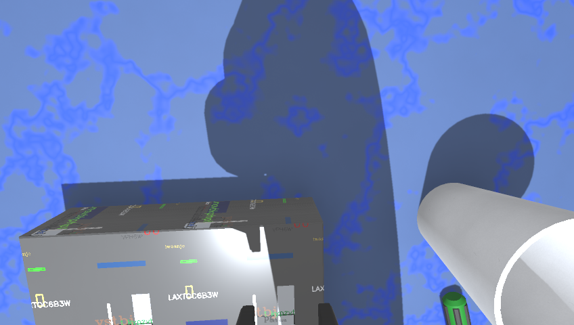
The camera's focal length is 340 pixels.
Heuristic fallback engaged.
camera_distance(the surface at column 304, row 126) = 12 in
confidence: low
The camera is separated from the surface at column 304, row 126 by 9.9 in.
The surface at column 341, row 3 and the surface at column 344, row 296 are 9 in apart.
